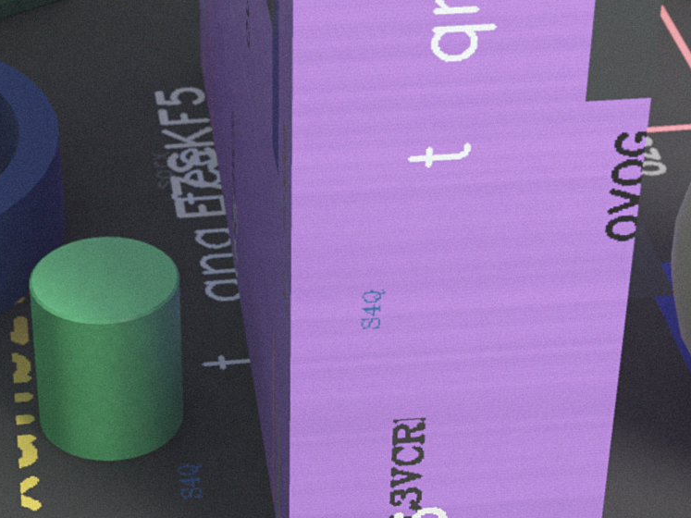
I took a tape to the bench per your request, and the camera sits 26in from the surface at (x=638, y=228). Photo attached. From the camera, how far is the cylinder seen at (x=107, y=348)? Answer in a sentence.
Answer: Relative to the camera, the cylinder seen at (x=107, y=348) sits at a depth of 21.5in.
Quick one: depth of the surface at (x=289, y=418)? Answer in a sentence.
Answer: Seen from the camera, the surface at (x=289, y=418) lies at a depth of 19.5in.
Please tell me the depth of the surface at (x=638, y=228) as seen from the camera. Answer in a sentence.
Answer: The scene depth at the surface at (x=638, y=228) is 26in.
